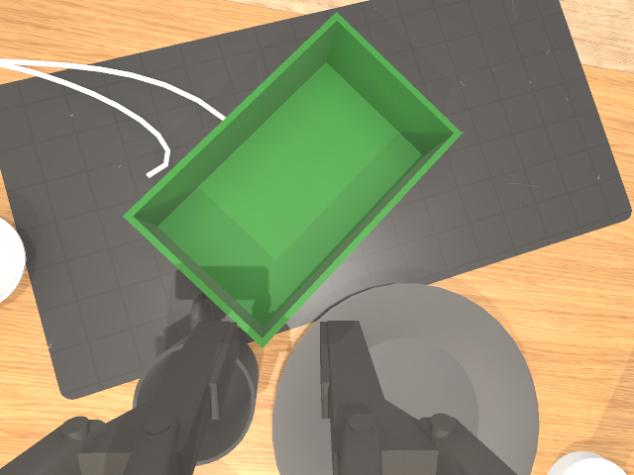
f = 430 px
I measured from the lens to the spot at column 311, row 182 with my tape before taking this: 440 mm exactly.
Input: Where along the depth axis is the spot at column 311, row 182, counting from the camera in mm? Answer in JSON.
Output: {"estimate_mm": 440}
